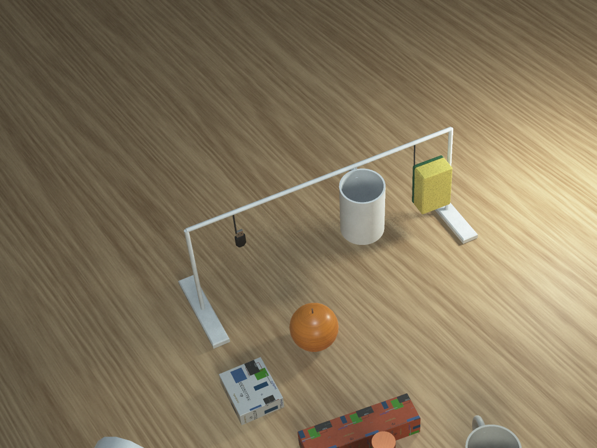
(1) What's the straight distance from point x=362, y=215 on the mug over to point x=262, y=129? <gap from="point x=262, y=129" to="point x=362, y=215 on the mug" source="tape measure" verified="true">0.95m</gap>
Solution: 0.95m
